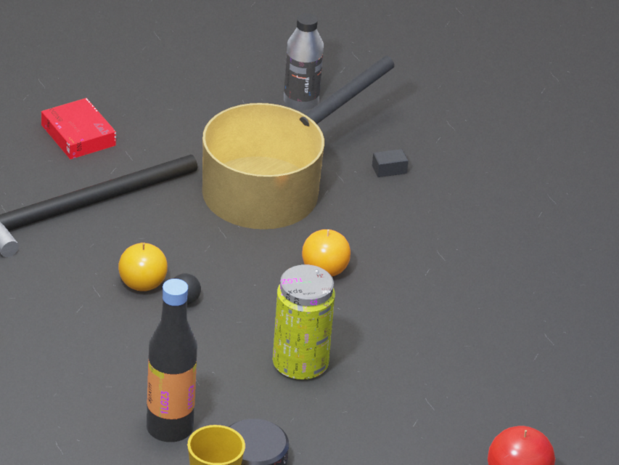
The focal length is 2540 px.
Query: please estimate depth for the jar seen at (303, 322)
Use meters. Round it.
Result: 3.2
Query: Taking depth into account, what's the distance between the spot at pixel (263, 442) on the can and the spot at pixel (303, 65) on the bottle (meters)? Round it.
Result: 0.8
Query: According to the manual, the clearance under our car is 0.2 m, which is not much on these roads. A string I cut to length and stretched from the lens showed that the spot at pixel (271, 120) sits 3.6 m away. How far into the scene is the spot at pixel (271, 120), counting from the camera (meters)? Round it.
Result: 3.6
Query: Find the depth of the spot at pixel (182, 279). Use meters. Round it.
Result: 3.4
